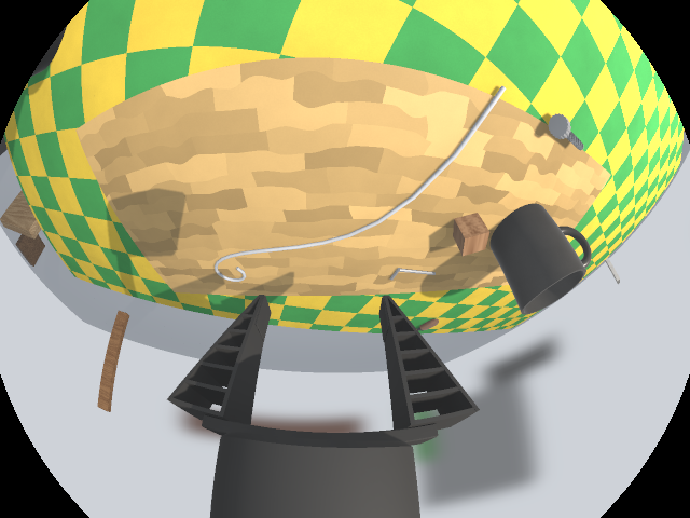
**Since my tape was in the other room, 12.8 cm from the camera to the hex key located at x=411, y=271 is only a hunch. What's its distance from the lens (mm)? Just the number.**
227

